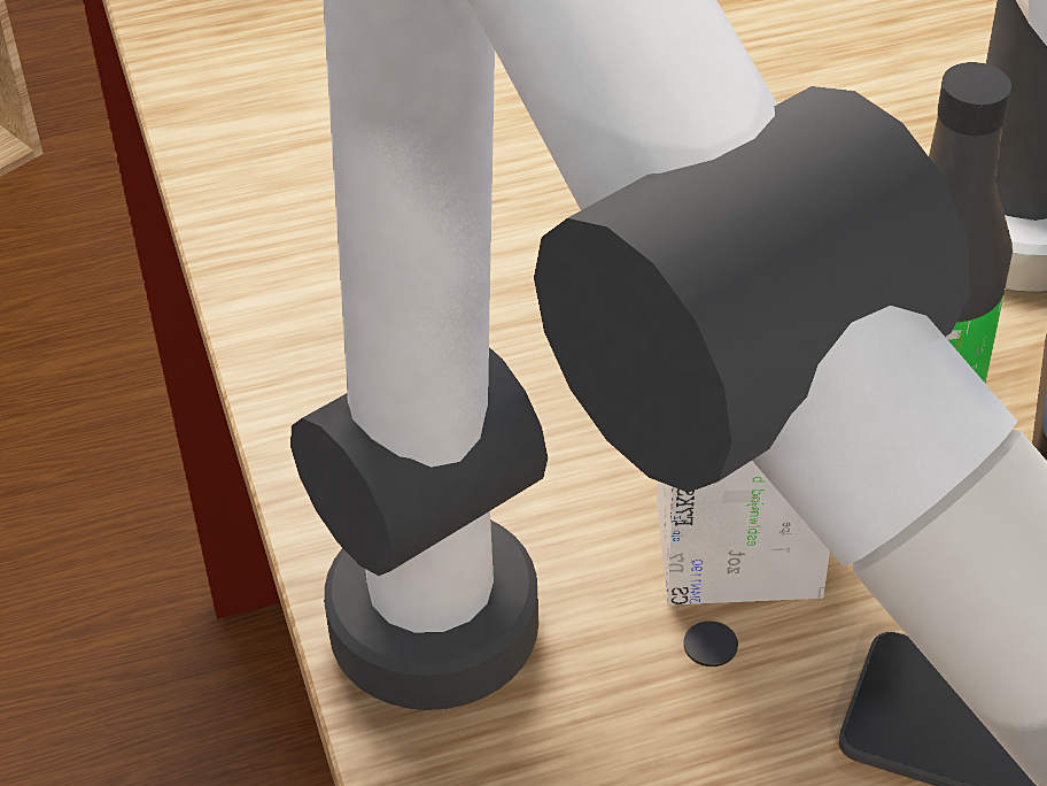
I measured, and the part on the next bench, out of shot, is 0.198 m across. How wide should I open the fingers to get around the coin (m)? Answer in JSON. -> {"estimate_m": 0.026}
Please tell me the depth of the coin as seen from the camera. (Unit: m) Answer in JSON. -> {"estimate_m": 0.966}
